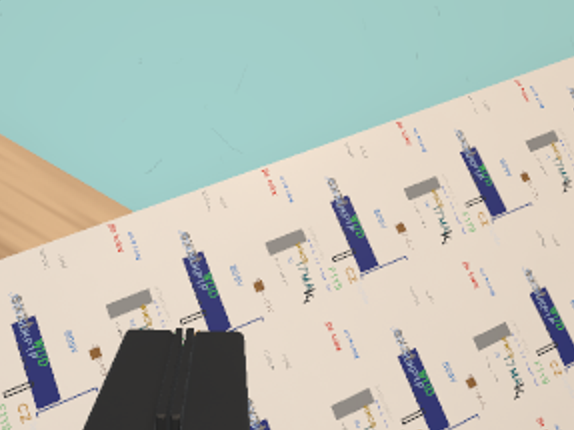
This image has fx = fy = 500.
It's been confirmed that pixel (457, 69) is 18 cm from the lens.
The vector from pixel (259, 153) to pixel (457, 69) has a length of 8 cm.
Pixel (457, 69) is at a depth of 18 cm.
